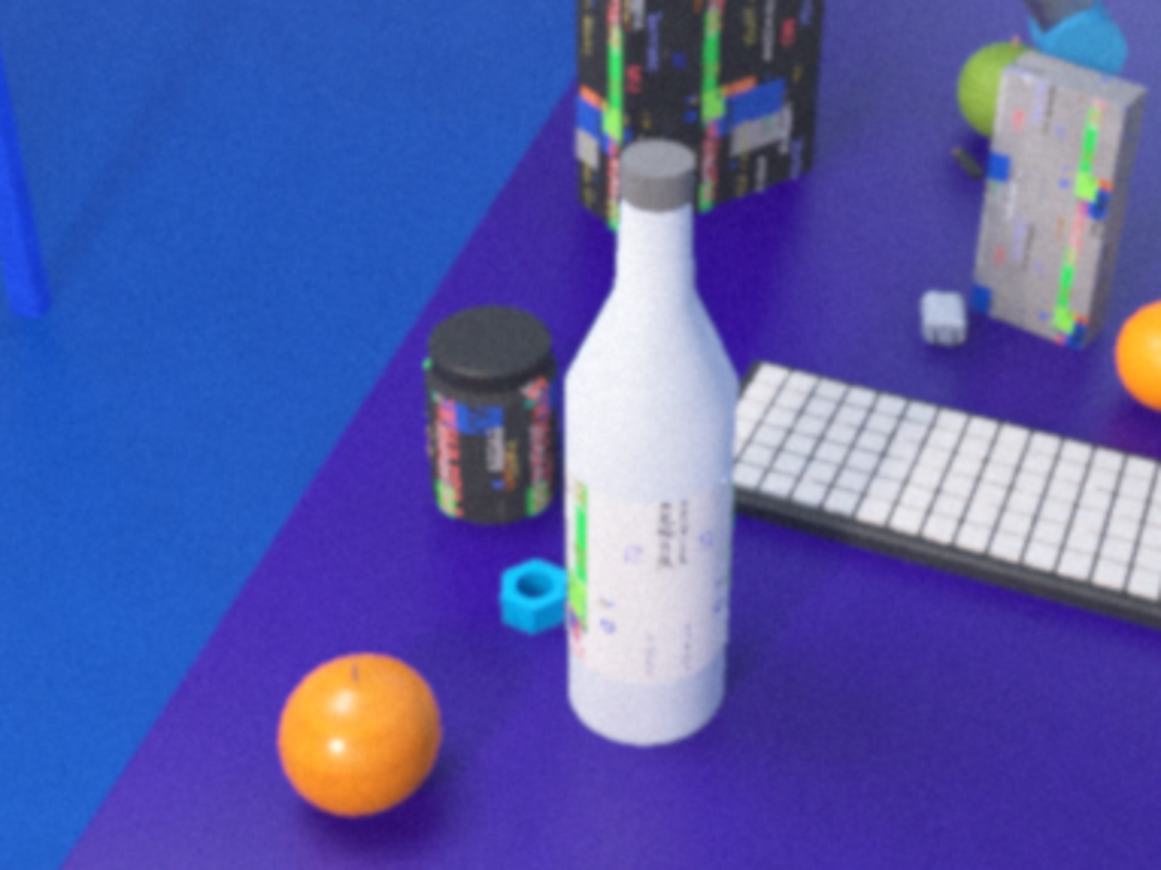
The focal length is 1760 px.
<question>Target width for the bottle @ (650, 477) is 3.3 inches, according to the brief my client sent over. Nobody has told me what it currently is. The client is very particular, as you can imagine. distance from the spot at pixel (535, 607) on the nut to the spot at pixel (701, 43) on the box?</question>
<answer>My estimate is 17.5 inches.</answer>
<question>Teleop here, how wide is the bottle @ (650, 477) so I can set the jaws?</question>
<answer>It measures about 2.9 inches.</answer>
